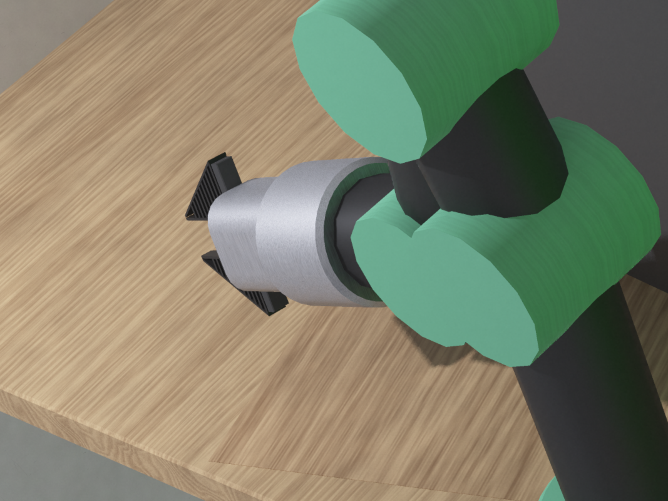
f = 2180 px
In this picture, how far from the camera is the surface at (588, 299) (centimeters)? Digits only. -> 92.2
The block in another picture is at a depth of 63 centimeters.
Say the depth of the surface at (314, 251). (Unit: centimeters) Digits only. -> 105.6
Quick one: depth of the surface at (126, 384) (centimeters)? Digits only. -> 130.4
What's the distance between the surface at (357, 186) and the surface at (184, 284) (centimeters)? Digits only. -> 32.8
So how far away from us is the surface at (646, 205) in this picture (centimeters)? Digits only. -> 92.7
